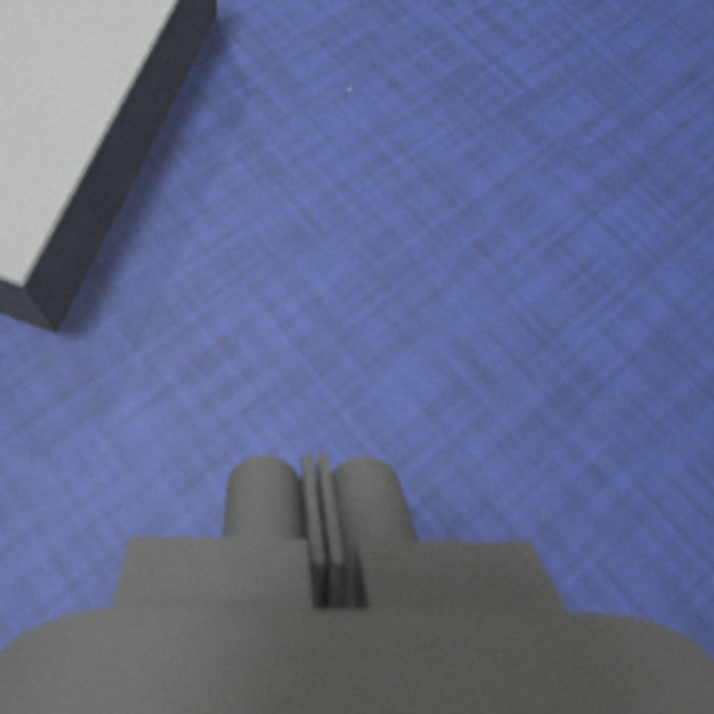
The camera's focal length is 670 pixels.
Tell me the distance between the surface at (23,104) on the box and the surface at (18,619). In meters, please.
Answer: Approximately 0.128 m
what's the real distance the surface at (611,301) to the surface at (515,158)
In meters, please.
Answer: Approximately 0.055 m
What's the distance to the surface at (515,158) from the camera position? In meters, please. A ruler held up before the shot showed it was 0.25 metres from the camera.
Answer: 0.25 m
